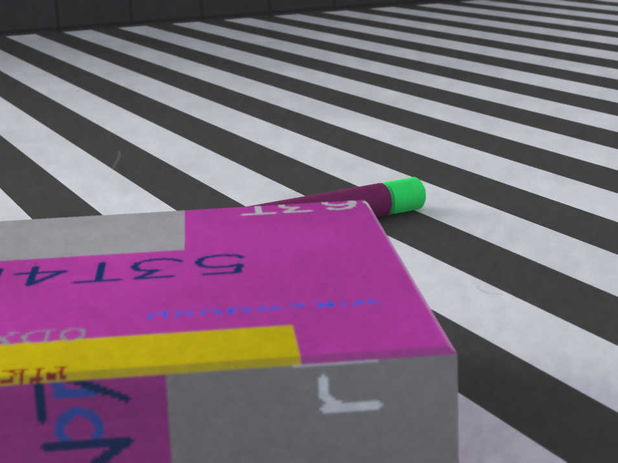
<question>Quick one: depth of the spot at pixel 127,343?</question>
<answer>about 158 millimeters</answer>
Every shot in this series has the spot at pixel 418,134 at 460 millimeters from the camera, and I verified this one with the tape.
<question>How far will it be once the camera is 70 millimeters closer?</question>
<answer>390 millimeters</answer>
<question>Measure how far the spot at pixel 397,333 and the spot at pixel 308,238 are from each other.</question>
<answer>about 51 millimeters</answer>
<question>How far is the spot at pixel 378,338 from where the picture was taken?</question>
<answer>about 166 millimeters</answer>
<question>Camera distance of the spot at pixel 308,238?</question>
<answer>about 216 millimeters</answer>
